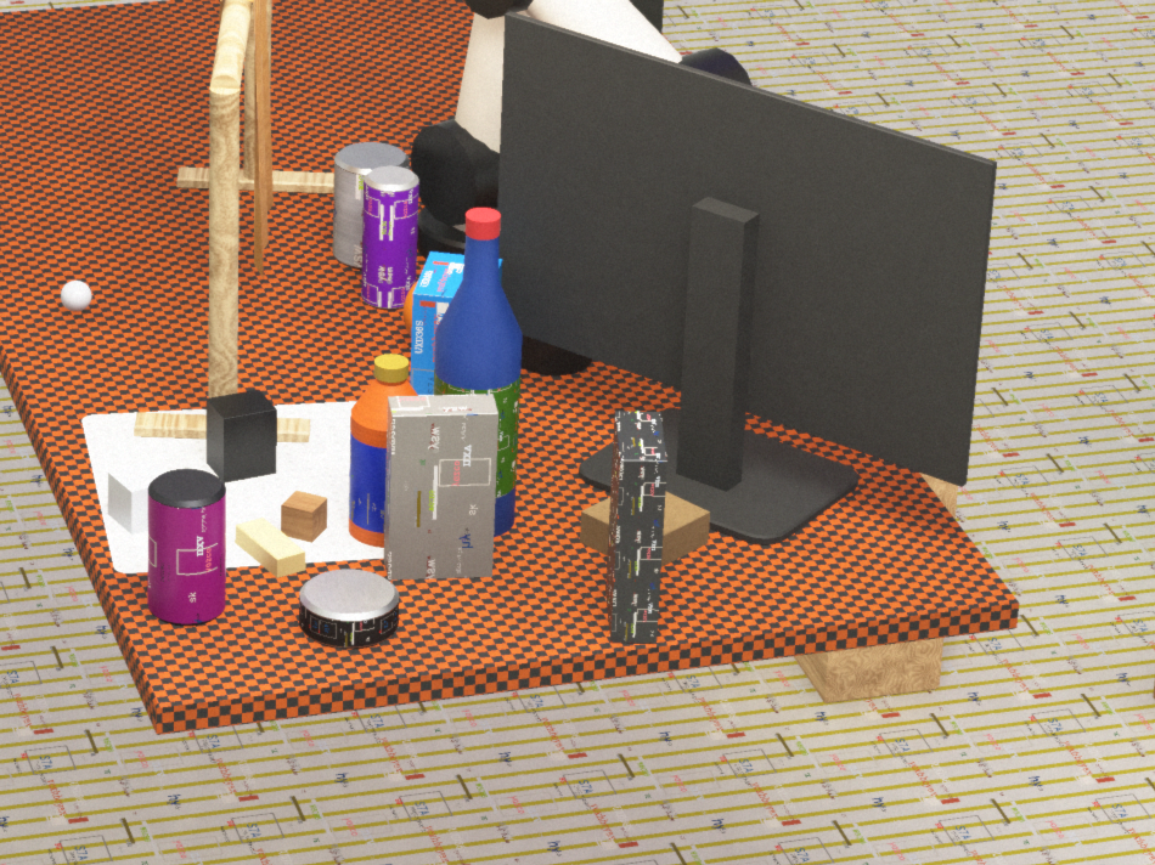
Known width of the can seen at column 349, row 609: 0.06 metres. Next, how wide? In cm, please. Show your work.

True span = 6.0 cm, as given
There's nothing to calculate: the width is 6.0 cm.
